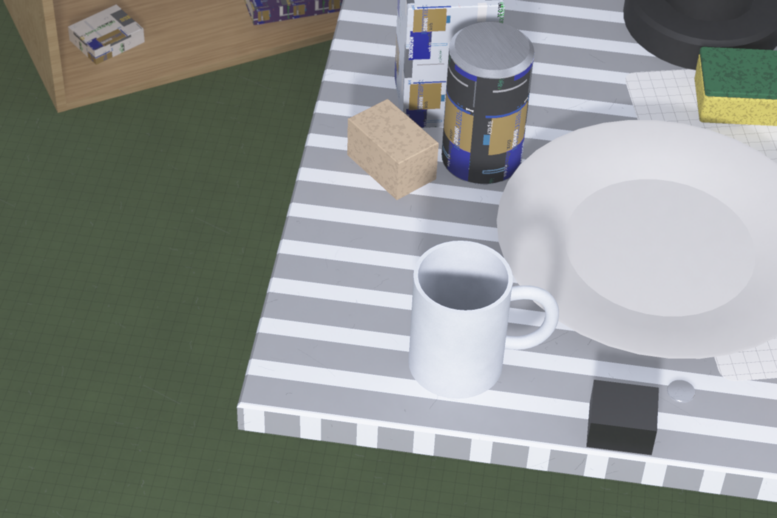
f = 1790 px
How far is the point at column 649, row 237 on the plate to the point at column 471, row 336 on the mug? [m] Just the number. 0.23
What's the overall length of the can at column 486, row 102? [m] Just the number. 0.13
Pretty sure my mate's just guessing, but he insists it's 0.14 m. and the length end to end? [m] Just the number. 0.13
